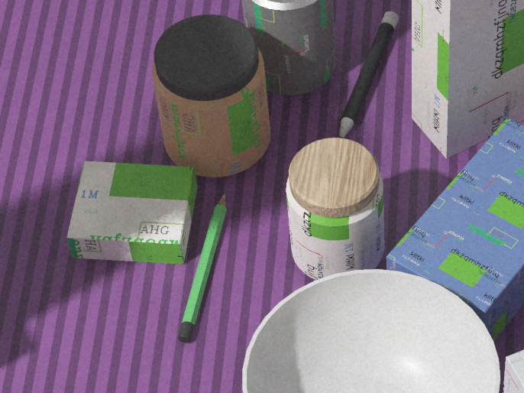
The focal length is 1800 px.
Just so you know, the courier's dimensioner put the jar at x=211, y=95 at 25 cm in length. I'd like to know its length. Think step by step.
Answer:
Actual span = 25.0 cm (given)
So the length is 25.0 cm.
